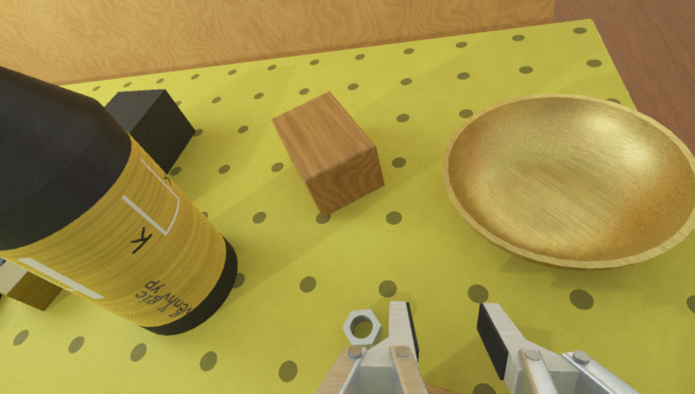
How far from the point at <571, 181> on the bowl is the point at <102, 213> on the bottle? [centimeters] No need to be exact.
22

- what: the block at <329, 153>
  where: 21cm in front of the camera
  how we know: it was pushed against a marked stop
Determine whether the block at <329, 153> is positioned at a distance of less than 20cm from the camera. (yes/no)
no

